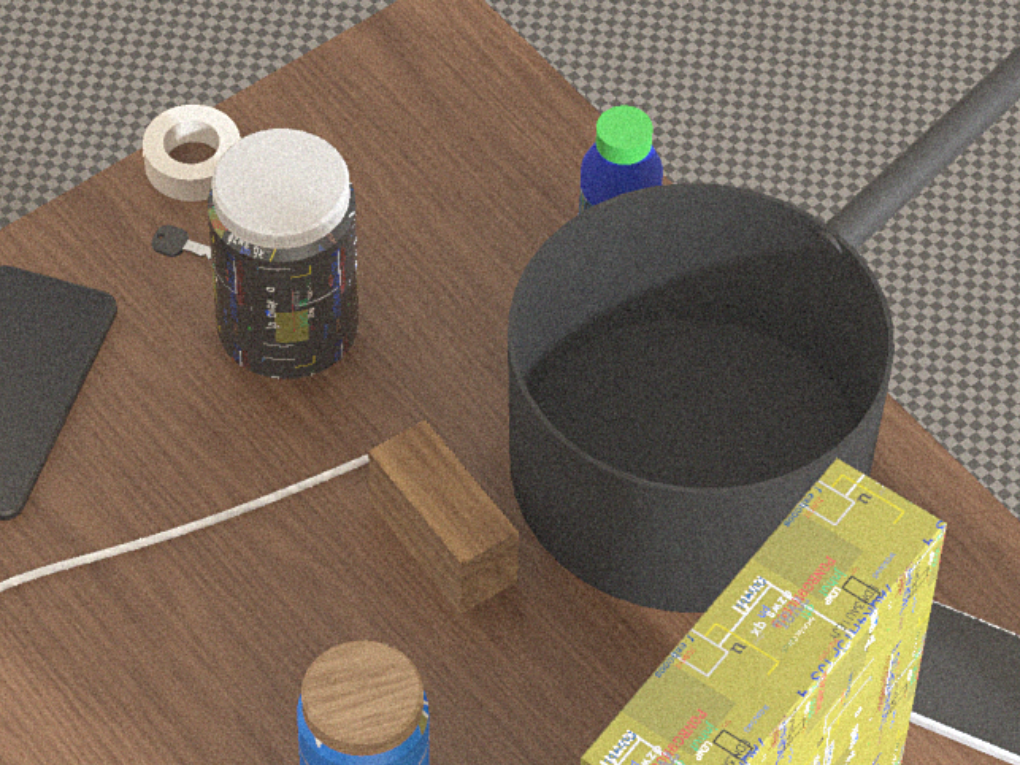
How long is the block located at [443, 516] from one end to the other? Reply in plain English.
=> It measures roughly 0.1 meters.
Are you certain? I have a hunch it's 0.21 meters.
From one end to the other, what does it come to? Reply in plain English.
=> It's about 0.1 meters long.
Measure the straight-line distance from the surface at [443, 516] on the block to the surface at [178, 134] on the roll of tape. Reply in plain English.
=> That's roughly 0.33 meters.
